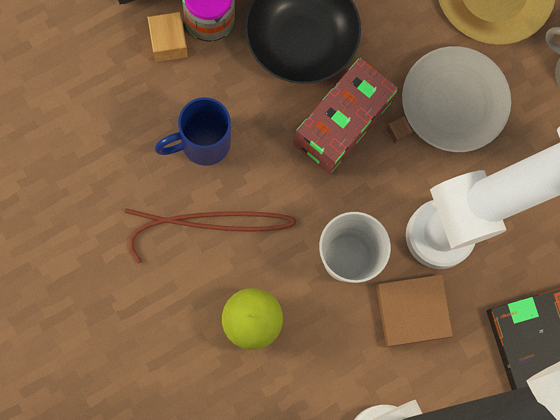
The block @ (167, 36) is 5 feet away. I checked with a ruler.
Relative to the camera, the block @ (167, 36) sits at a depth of 5 feet.
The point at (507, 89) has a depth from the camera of 5.1 feet.
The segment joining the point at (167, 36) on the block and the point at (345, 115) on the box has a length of 0.9 feet.
